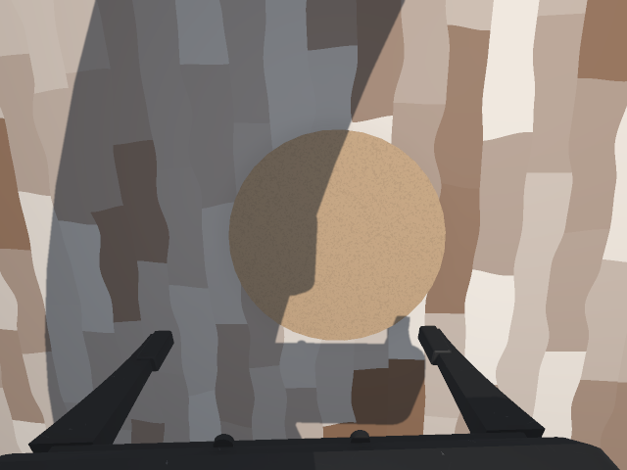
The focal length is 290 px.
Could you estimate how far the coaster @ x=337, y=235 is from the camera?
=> Roughly 5.4 inches
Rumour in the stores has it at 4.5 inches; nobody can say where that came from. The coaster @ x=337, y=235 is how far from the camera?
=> Roughly 5.4 inches
